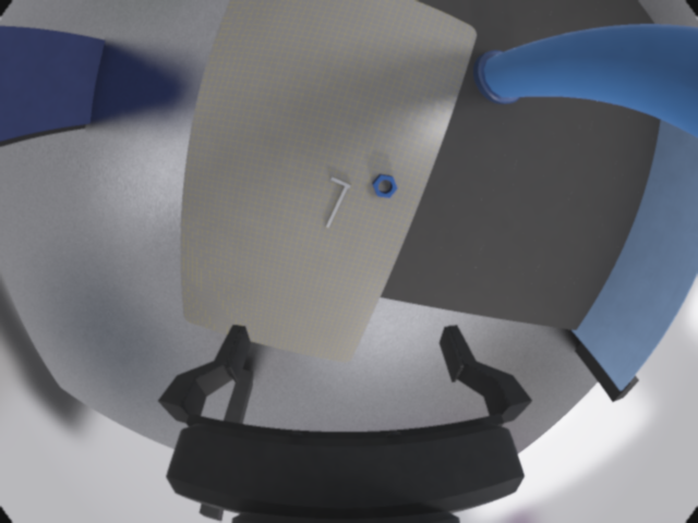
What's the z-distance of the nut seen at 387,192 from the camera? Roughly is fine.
It's about 38cm away.
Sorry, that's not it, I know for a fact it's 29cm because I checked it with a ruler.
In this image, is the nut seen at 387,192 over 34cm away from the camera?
No.
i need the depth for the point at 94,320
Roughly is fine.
The camera is 122cm from the point at 94,320.
